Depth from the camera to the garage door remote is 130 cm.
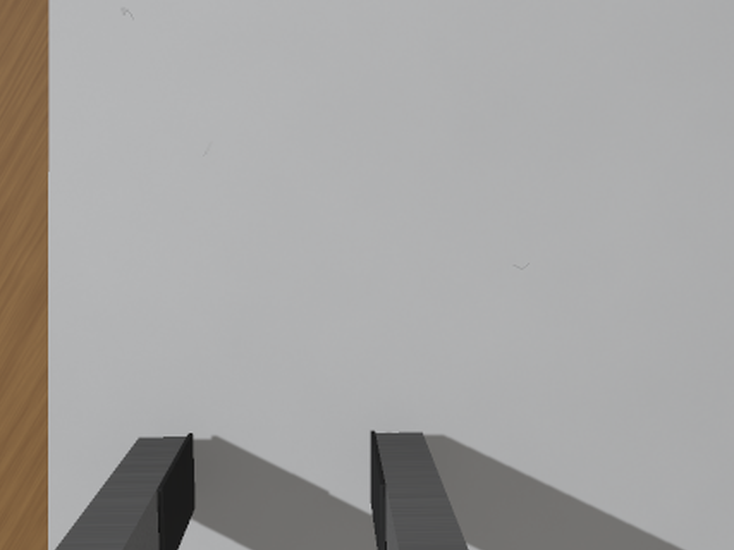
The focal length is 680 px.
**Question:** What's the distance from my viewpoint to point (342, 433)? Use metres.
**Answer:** Estimated at 0.145 meters.

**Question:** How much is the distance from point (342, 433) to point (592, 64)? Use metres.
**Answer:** It comes to 0.091 meters.

